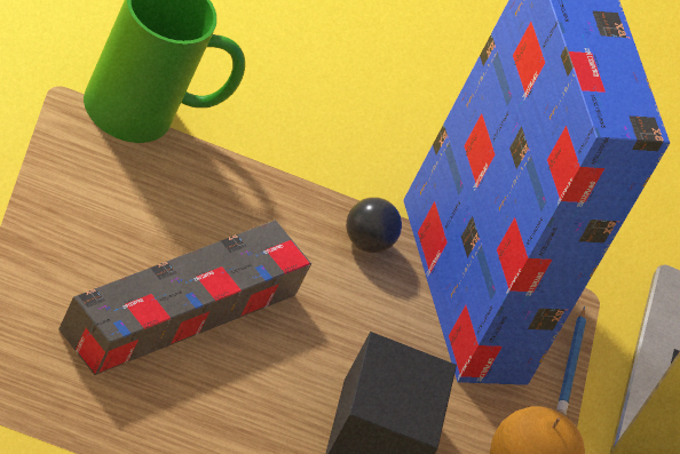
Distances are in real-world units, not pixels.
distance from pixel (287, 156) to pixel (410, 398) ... 0.3 meters
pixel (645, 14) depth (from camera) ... 3.4 meters
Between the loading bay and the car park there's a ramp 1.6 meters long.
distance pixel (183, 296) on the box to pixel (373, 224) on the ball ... 0.2 meters
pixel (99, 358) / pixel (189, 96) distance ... 0.3 meters
